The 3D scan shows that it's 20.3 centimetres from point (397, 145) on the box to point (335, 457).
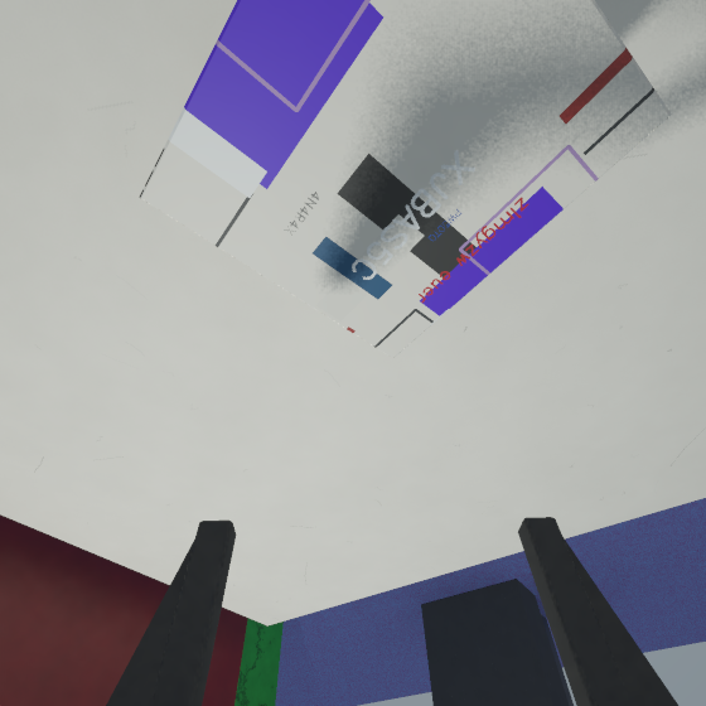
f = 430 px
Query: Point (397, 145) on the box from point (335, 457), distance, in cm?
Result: 20.3
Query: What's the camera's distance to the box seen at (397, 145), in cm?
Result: 9.6
